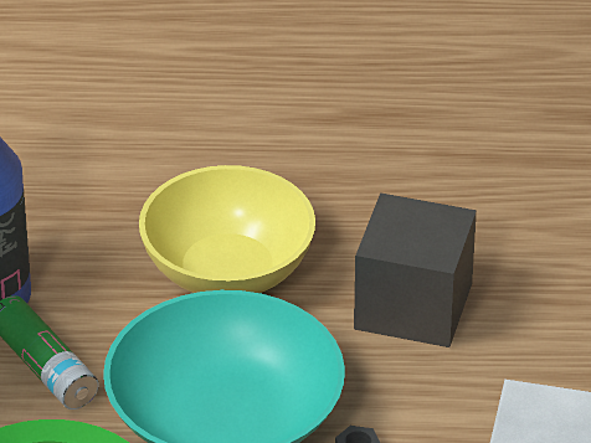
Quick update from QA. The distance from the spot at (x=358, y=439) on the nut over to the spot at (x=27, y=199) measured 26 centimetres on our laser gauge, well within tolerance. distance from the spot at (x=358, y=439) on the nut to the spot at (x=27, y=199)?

26 centimetres

